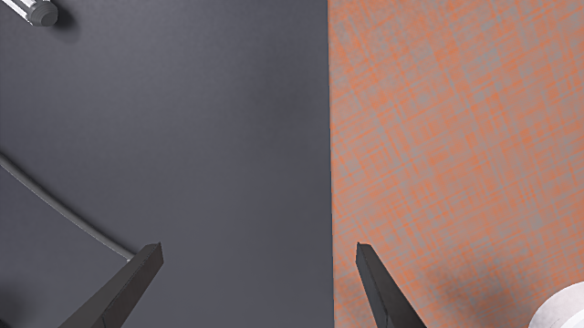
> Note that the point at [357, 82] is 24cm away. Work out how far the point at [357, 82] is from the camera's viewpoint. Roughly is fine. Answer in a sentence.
The camera is 24cm from the point at [357, 82].
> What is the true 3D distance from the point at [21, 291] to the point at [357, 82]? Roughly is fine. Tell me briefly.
38cm
